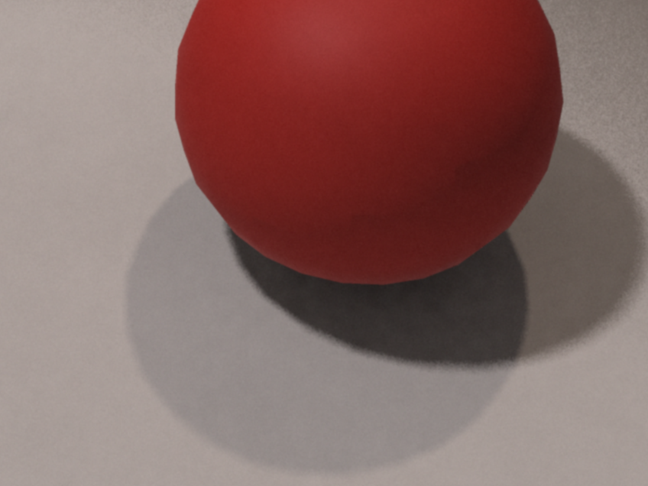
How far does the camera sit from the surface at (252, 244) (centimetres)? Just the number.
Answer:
72.4
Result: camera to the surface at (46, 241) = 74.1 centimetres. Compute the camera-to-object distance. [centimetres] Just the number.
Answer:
74.1
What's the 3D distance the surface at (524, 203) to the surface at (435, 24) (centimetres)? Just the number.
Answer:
4.8
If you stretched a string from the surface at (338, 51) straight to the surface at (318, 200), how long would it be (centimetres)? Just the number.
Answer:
2.9
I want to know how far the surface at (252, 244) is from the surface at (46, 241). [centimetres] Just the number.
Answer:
4.6
